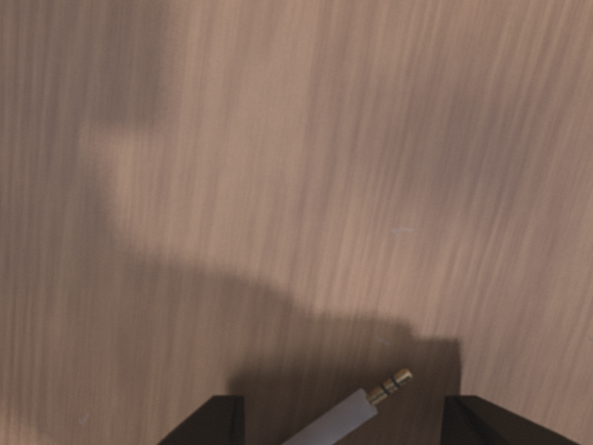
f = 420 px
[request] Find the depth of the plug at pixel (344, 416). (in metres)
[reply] 0.115
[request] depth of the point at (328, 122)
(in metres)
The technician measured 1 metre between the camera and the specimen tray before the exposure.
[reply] 0.105
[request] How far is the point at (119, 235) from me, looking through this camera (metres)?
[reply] 0.109
